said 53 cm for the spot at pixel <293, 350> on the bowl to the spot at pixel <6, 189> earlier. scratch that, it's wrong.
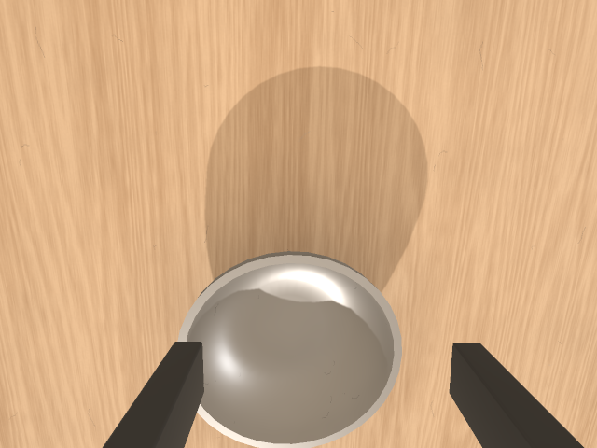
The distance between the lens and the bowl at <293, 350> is 19 cm.
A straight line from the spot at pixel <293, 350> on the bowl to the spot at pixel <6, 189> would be 13 cm long.
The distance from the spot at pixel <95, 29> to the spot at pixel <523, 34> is 15 cm.
